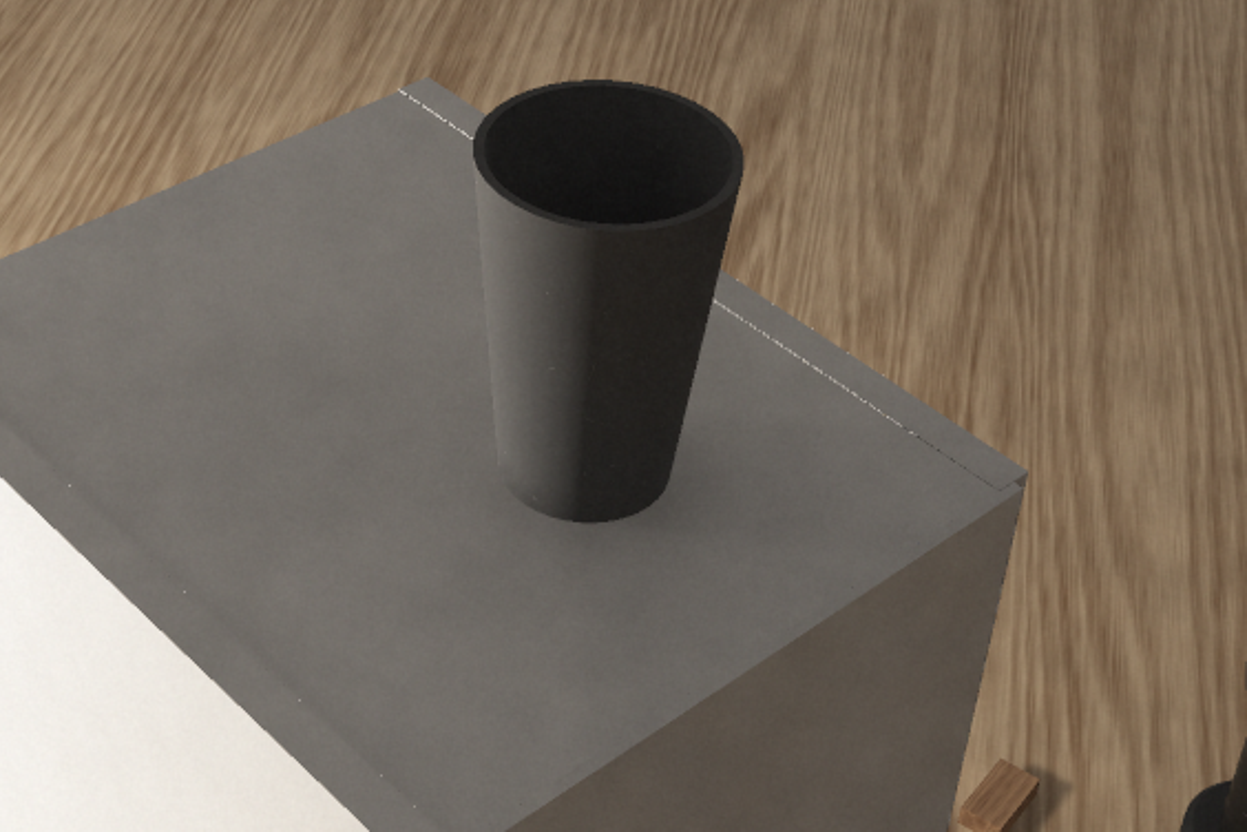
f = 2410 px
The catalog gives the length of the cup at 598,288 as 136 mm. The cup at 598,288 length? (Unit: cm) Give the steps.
Physical span ≈ 13.6 cm (given)
So the length is 13.6 cm.
